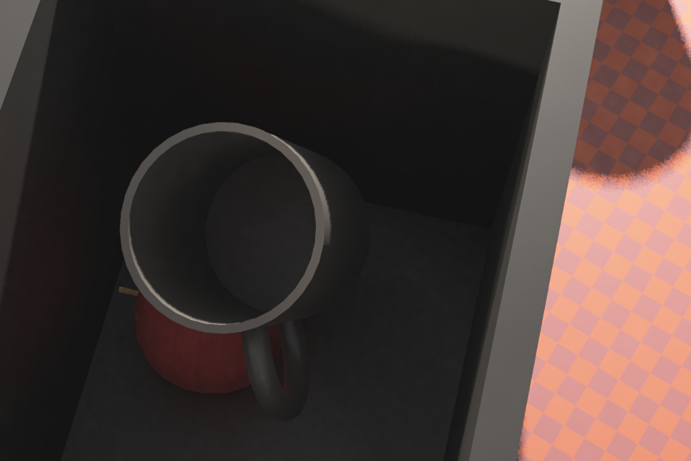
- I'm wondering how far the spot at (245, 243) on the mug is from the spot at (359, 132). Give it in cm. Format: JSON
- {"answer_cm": 7.3}
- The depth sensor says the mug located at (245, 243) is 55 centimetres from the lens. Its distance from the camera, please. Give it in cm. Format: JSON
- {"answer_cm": 55}
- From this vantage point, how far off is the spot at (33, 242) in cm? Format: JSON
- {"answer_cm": 49.2}
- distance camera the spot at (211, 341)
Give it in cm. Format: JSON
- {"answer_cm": 55.5}
